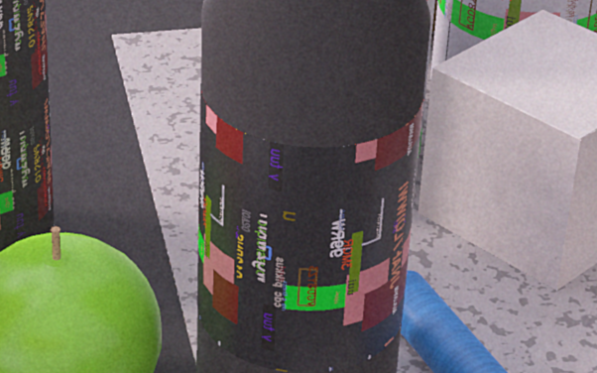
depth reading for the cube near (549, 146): 56 cm
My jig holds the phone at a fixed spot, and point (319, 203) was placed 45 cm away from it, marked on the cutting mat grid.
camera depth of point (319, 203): 45 cm
